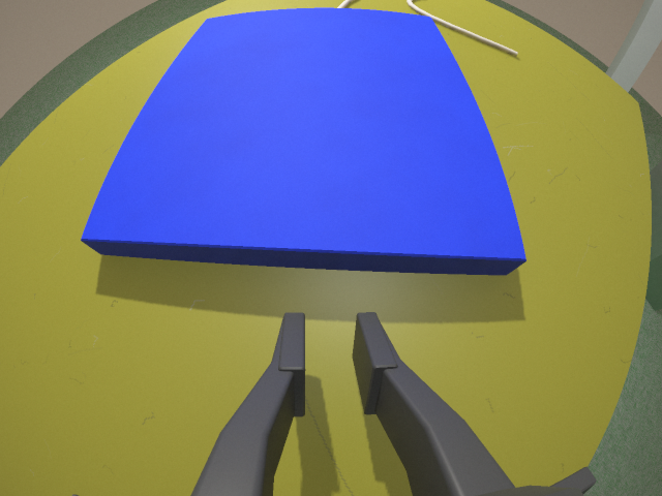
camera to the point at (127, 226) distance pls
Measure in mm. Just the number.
117
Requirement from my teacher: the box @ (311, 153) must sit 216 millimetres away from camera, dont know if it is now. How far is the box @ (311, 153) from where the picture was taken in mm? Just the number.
133
